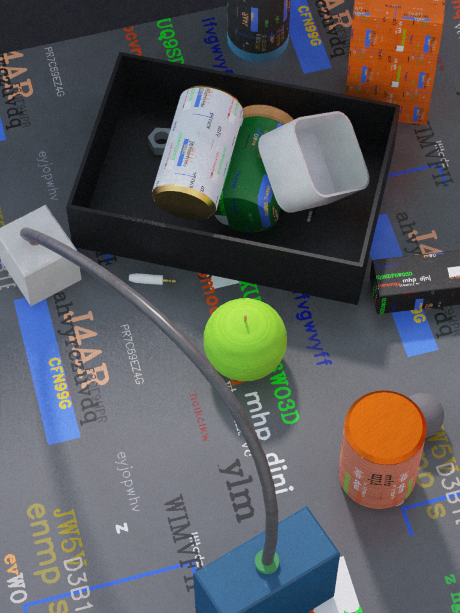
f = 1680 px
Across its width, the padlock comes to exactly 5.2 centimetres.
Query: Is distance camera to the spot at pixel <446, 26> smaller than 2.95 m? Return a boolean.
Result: True
